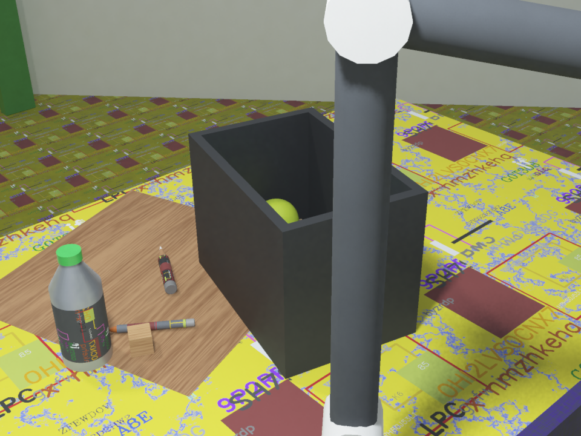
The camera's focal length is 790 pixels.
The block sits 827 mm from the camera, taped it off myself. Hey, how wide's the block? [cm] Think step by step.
Depth ≈ 82.7 cm (your figure)
Opposite edges: (128, 342), (152, 338)
Size in pixels = √((152 - 128)² + (342 - 338)²) = 24 px
True size = depth · size in pixels / focal length = 82.7 · 24 / 790 = 2.5 cm
